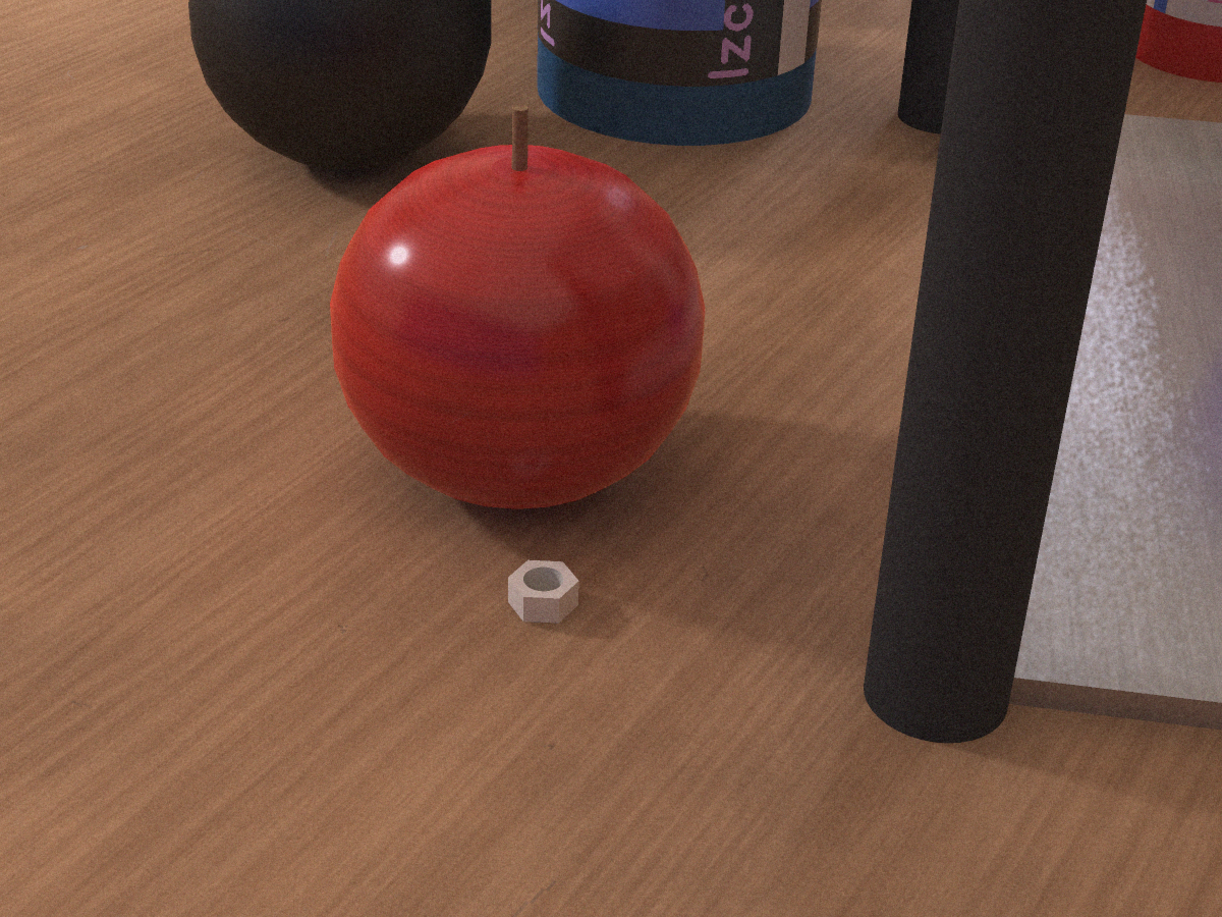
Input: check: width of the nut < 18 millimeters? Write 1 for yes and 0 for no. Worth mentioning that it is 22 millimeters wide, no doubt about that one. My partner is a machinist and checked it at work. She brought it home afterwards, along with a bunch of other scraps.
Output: 0
